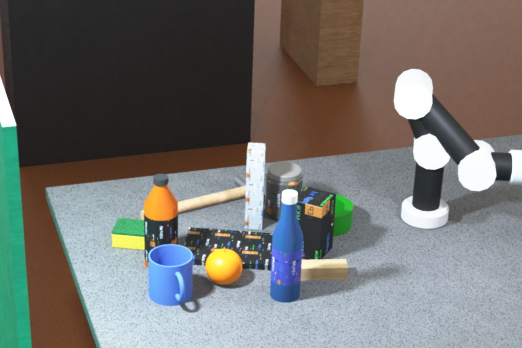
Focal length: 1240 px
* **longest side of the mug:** 0.13 m
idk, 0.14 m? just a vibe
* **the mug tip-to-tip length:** 0.13 m
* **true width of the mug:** 0.09 m
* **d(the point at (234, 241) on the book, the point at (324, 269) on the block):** 0.22 m
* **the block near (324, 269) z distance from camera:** 2.54 m
